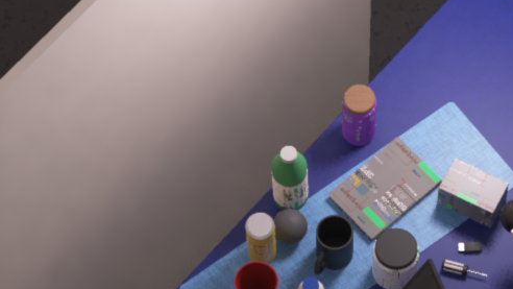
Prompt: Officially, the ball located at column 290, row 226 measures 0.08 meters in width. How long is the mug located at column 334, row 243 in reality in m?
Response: 0.14

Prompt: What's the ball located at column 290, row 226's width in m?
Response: 0.08

